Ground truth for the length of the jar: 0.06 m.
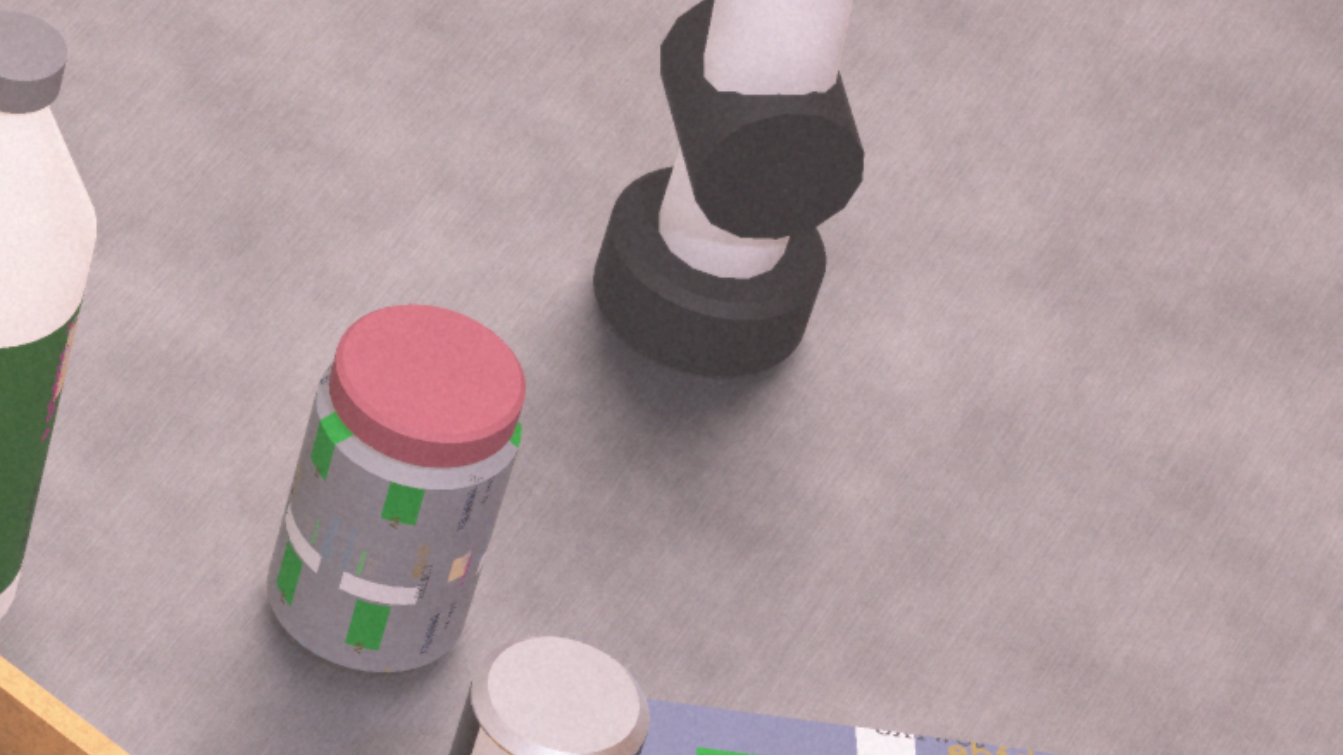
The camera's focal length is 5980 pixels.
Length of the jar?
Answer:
0.06 m
